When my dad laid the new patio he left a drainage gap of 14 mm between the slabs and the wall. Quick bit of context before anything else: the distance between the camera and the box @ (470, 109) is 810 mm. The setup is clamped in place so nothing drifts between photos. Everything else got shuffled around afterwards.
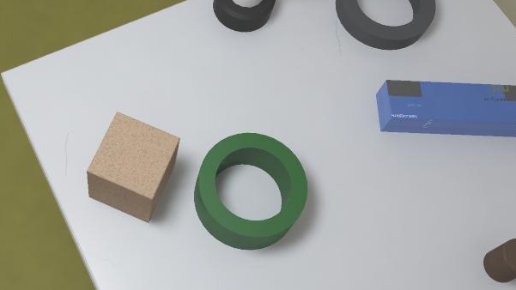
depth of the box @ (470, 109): 810 mm
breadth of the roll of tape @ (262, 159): 107 mm
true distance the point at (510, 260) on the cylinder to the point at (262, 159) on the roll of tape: 255 mm
